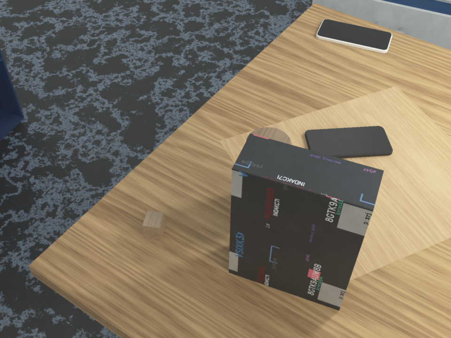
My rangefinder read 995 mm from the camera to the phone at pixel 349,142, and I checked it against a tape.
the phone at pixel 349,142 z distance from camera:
995 mm
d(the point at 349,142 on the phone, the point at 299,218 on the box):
375 mm
